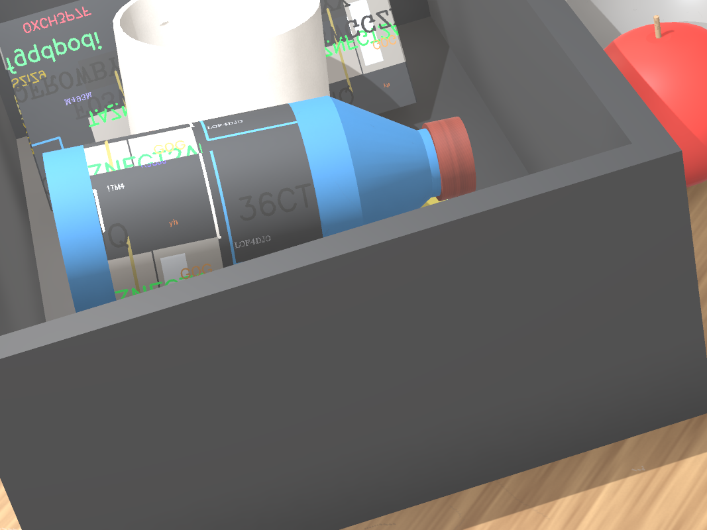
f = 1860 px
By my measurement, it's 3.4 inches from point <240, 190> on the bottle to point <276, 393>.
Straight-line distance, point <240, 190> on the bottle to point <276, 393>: 3.4 inches.
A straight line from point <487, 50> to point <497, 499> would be 12 inches long.
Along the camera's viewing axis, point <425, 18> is 46.7 inches out.
